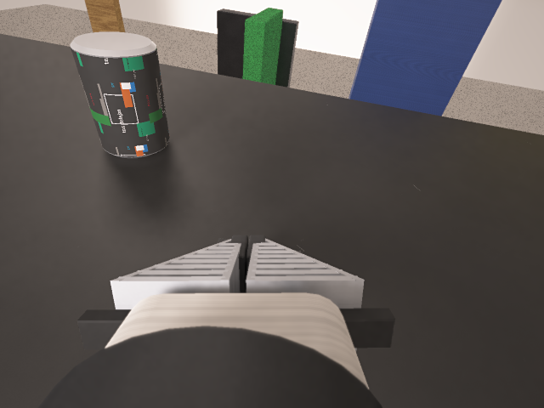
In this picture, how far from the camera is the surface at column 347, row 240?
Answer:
~262 millimetres
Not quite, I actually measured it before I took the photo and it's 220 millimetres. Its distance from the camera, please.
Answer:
220 millimetres
